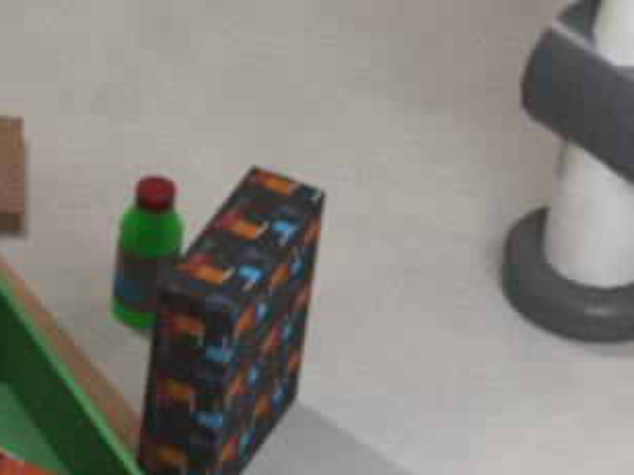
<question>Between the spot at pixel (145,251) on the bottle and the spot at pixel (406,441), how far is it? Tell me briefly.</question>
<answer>approx 0.8 ft</answer>
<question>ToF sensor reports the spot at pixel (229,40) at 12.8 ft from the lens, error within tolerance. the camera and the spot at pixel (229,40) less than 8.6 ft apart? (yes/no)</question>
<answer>no</answer>
